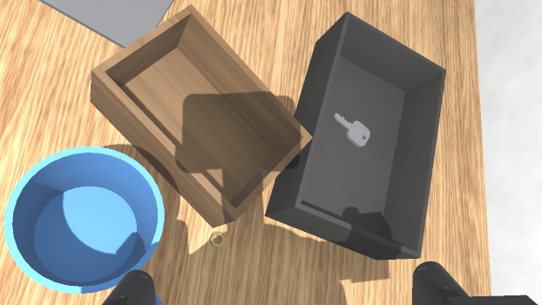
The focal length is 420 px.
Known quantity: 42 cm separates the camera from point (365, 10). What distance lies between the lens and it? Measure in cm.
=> 42 cm.
